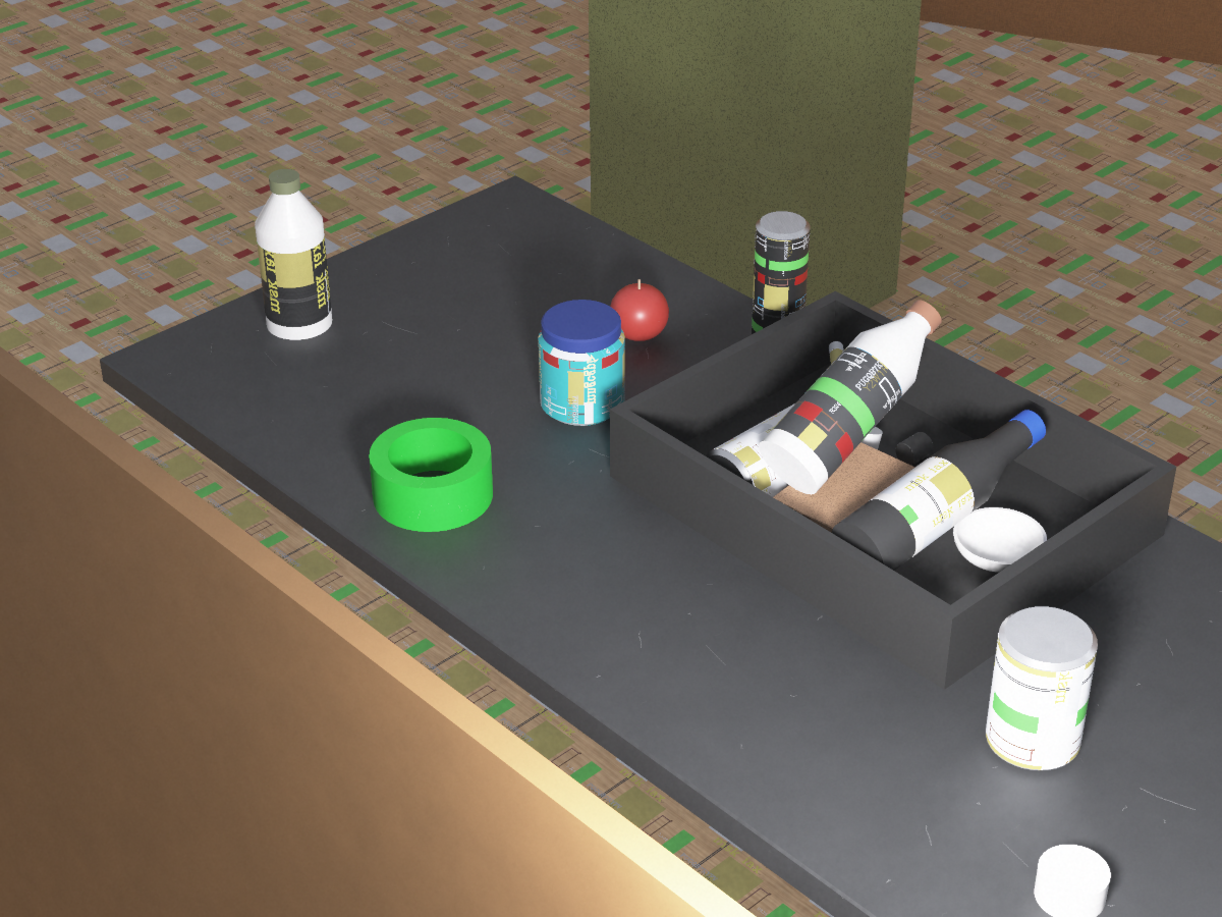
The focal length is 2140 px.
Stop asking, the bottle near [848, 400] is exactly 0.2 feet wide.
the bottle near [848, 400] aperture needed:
0.2 feet
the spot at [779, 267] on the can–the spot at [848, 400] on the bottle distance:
0.9 feet
